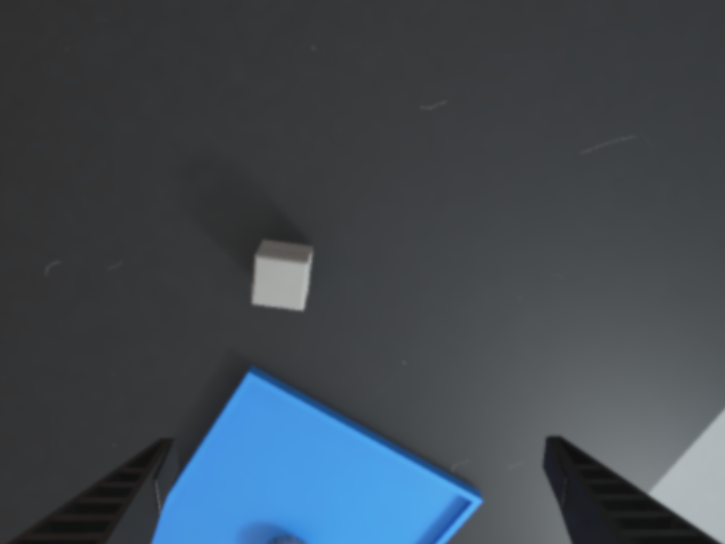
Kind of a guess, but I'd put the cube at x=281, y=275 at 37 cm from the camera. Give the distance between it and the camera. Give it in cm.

Approximately 42 cm

